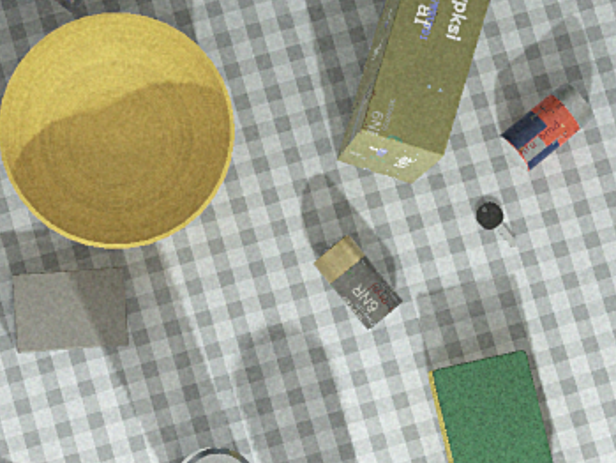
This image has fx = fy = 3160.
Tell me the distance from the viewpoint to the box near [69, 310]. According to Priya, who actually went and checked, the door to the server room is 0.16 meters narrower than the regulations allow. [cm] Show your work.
True size ≈ 5.4 cm
Opposite edges: (67, 270), (73, 348)
Size in the image = √((73 − 67)² + (348 − 270)²) = 78 px
Distance from the camera = focal length × true size / size in the image = 3160 × 5.4 / 78 = 218.8 cm
